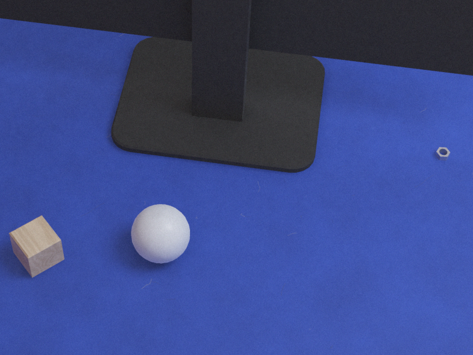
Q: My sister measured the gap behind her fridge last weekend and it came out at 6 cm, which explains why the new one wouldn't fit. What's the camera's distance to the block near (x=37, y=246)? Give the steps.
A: Physical span: about 4.6 cm
Opposite edges: (17, 257), (56, 234)
Apparent span = sqrt((56 - 17)^2 + (257 - 234)^2) = 45 px
Focal length: about 1030 px
Distance = focal length * physical span / apparent span = 1030 * 4.6 / 45 = 105.3 cm
